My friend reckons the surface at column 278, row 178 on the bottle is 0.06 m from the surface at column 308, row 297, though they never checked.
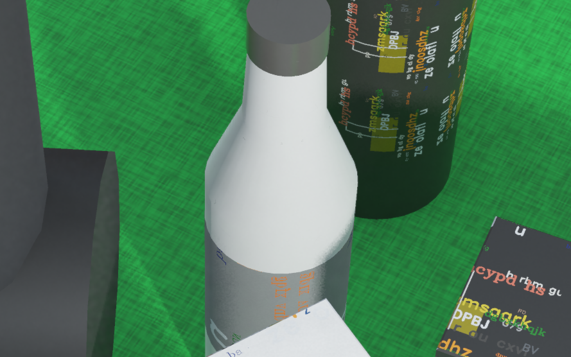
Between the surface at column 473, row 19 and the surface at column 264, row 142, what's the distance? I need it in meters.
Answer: 0.17 m
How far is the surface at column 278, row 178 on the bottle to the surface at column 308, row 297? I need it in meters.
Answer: 0.07 m
